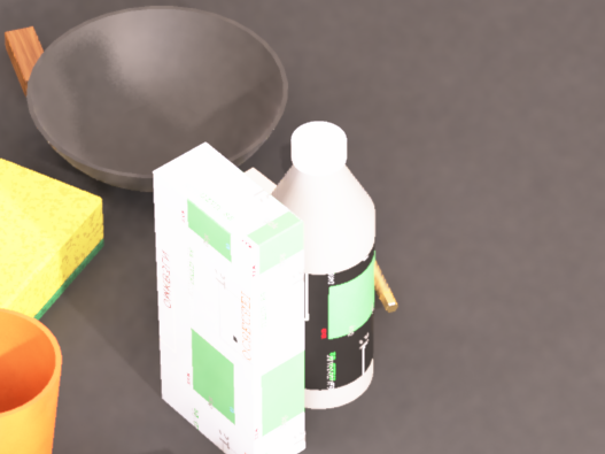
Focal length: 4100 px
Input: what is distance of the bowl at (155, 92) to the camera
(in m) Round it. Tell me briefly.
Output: Somewhere near 2.6 metres.
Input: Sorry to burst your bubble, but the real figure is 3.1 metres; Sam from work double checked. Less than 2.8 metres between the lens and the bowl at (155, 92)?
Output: No
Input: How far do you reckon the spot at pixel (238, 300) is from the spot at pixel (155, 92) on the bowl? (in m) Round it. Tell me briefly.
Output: It comes to 0.4 metres.
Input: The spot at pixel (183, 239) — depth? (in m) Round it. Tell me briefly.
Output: Depth: 2.7 metres.
